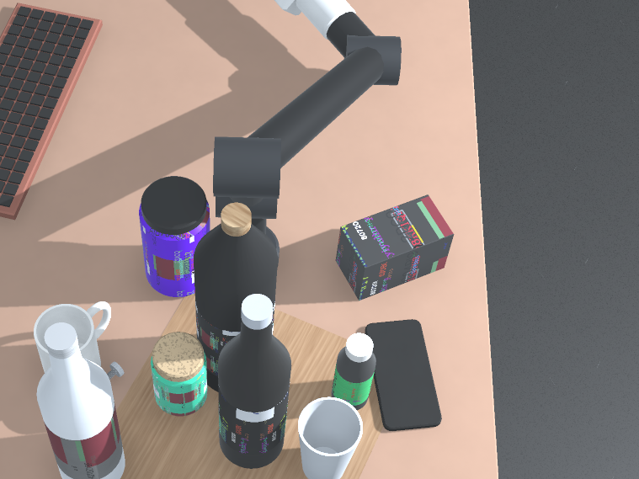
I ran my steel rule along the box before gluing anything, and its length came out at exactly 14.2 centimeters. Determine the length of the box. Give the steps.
True size ≈ 14.2 cm (as stated)
No estimate is needed, so the answer is 14.2 cm.
